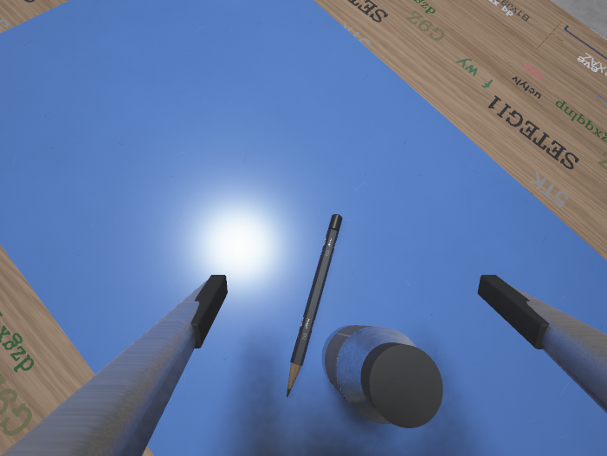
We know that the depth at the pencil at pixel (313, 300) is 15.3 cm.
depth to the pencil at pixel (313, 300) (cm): 15.3
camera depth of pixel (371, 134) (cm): 19.1
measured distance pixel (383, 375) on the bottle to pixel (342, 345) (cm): 2.8
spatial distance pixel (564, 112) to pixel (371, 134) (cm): 14.1
